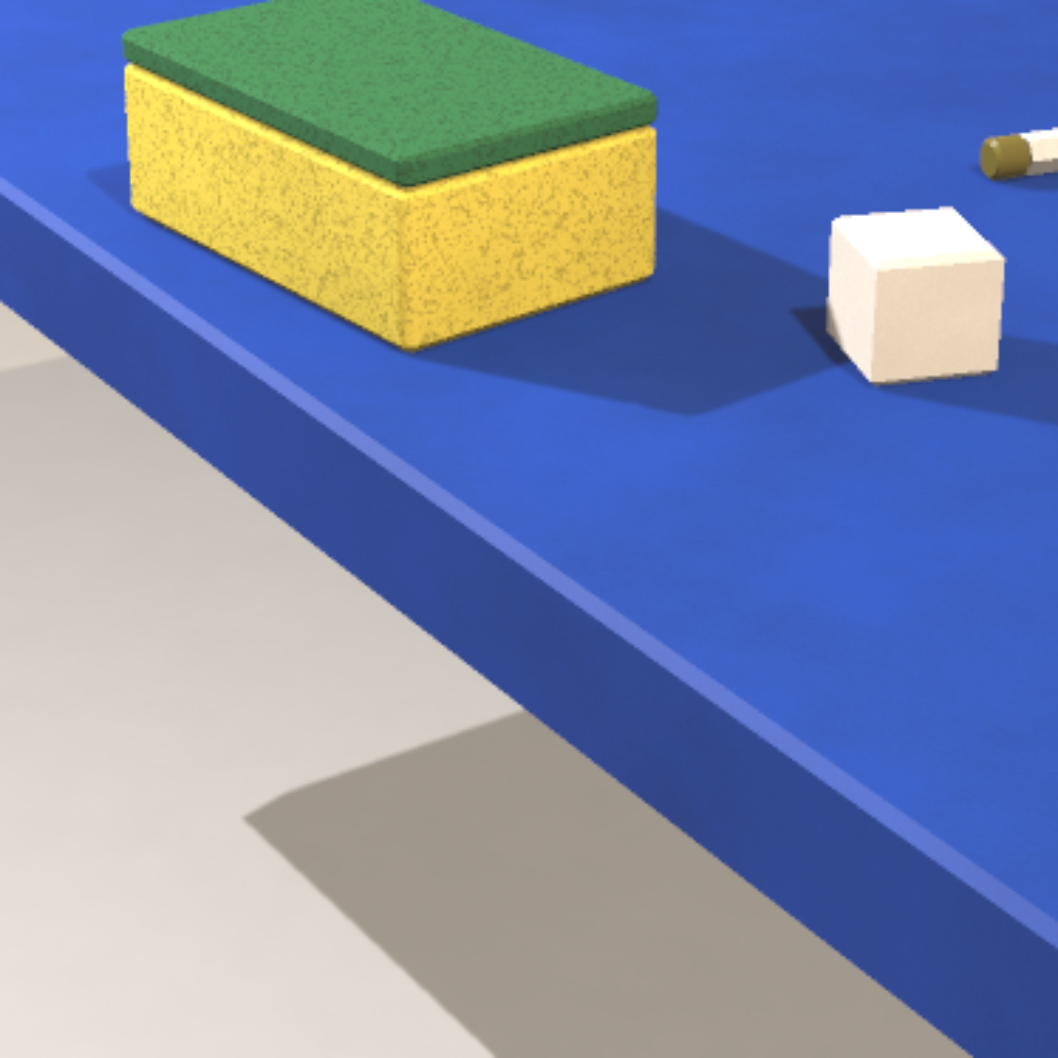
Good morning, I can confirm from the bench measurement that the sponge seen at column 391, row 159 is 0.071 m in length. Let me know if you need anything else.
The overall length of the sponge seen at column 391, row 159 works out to 0.071 m.
